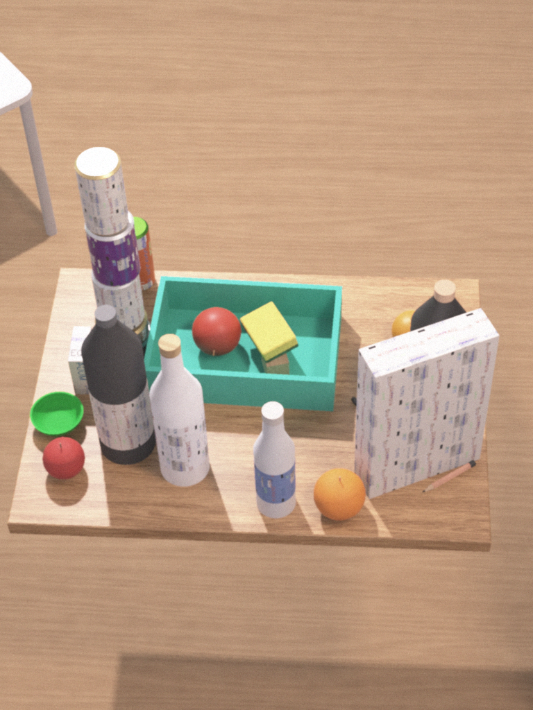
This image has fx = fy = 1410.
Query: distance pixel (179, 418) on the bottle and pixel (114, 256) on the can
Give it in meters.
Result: About 0.28 m.
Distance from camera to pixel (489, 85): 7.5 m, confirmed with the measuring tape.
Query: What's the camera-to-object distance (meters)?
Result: The depth is 7.5 m.
